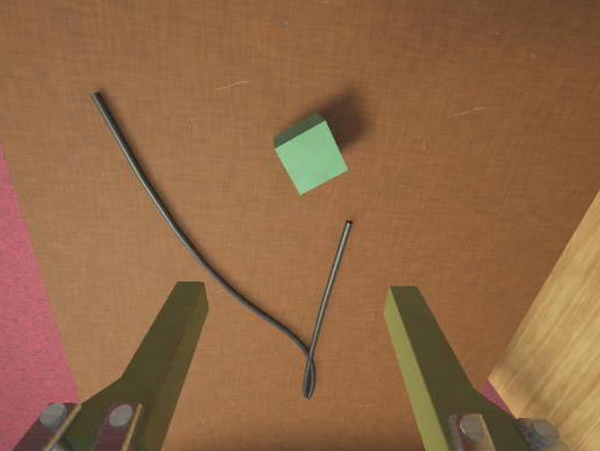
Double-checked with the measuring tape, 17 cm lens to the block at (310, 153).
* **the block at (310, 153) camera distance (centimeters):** 17
